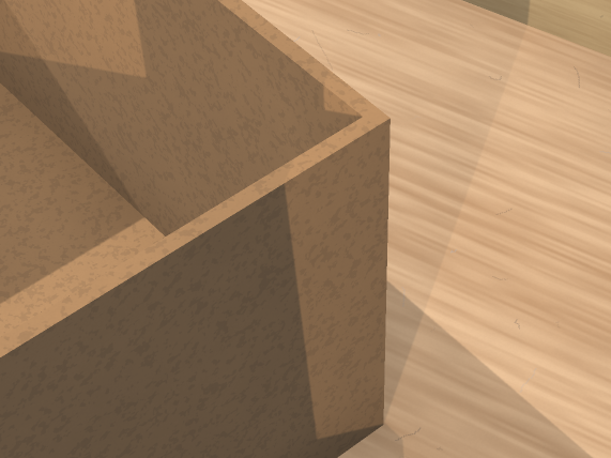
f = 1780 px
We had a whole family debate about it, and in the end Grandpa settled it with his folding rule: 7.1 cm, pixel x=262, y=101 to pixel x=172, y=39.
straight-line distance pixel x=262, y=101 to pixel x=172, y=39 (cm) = 7.1
